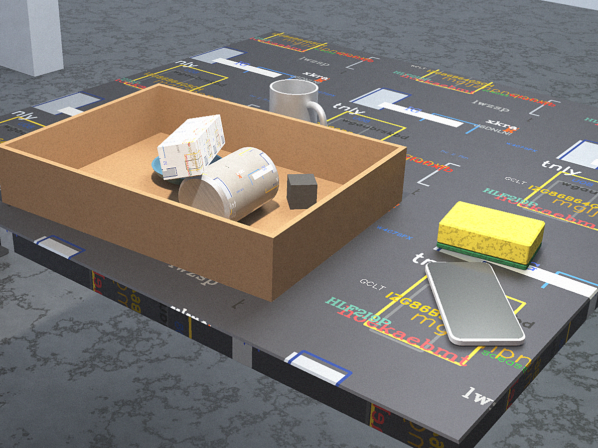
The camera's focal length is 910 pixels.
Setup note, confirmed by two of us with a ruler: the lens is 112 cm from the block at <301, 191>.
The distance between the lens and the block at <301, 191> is 112 cm.
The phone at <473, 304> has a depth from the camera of 94 cm.
